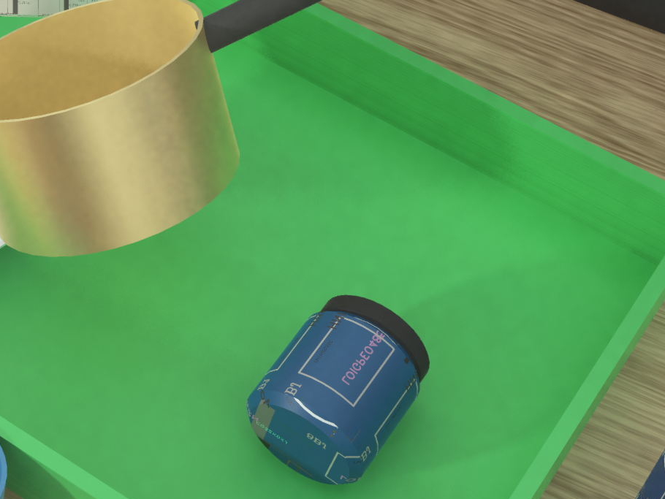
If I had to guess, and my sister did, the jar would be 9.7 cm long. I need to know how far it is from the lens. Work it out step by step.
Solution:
Physical size ≈ 11.8 cm
Edge pixels: (284, 463), (396, 314)
Apparent size = √((396 - 284)² + (463 - 314)²) = 186 px
Focal length ≈ 1630 px
Distance from the camera = focal length × physical size / apparent size = 1630 × 11.8 / 186 = 103.4 cm
